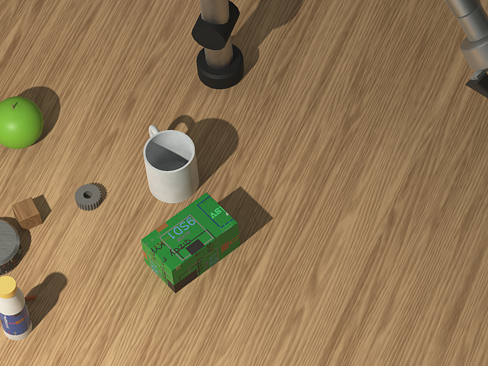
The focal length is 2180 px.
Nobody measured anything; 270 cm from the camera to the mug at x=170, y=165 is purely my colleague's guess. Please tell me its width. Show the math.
Distance ≈ 323.1 cm
Endpoints: (145, 166), (196, 159)
Size in the image = √((196 - 145)² + (166 - 159)²) = 51 px
Physical size = distance × size in the image / focal length = 323.1 × 51 / 2180 = 7.6 cm
